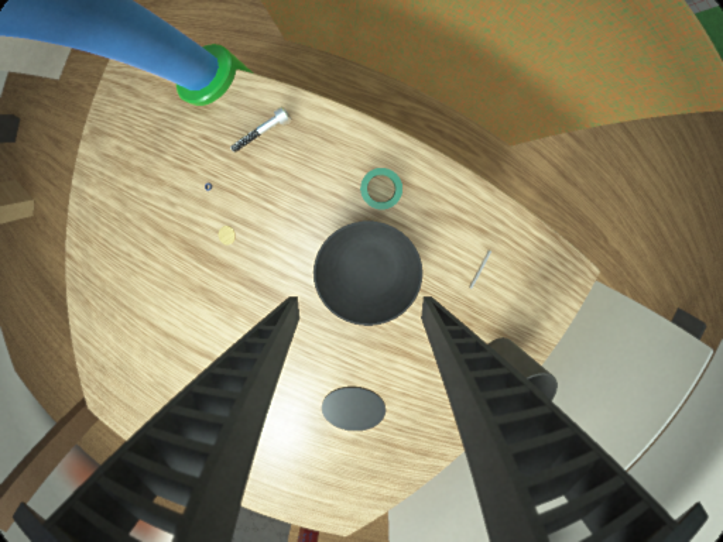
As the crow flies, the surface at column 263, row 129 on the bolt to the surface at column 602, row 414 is 71.2cm.
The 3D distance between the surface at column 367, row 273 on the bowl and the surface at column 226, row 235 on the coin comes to 19.2cm.
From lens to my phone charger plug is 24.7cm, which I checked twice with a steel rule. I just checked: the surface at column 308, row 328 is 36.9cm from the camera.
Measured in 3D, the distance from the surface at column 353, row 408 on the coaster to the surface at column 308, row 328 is 15.8cm.
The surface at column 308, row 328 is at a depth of 36.9cm.
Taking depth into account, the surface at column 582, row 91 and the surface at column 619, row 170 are 93.1cm apart.
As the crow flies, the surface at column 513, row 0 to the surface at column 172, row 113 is 56.4cm.
